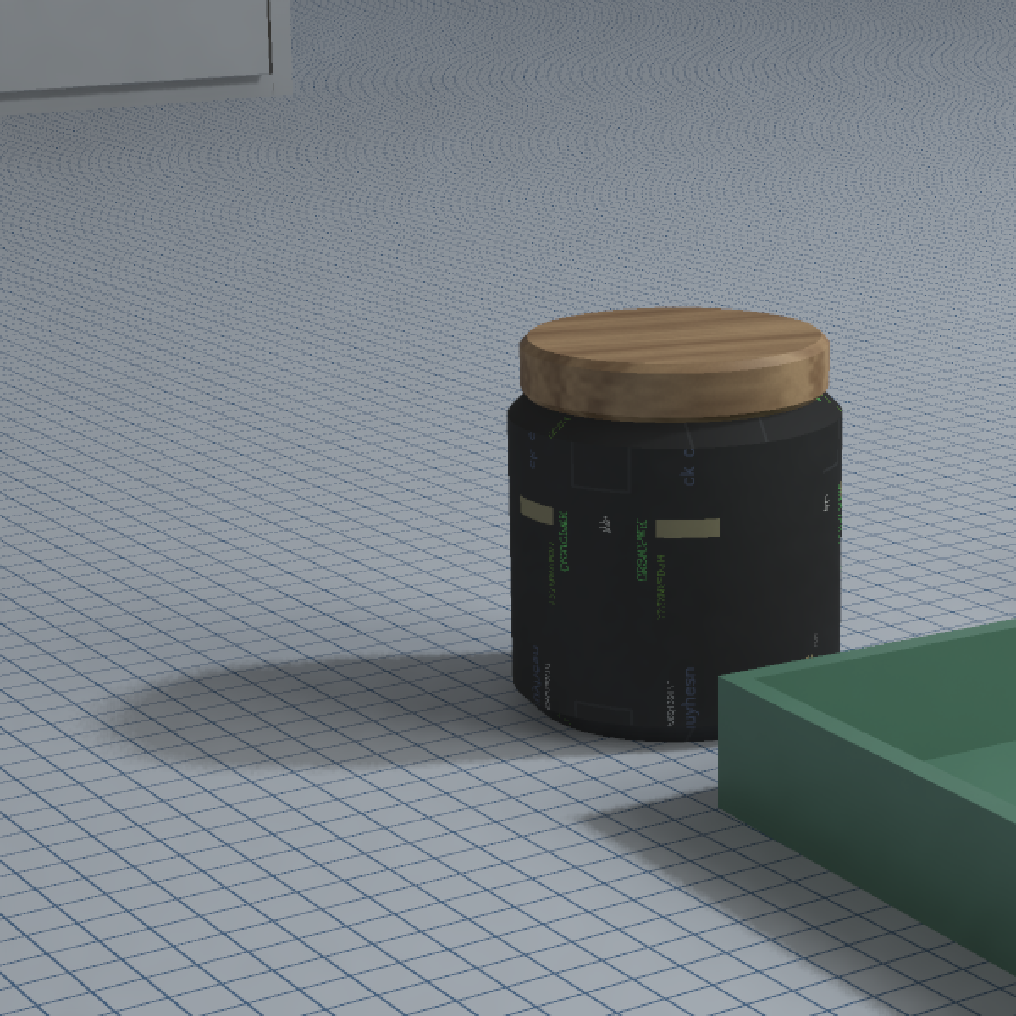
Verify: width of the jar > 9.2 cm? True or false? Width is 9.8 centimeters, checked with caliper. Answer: true
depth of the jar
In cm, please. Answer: 80.1 cm
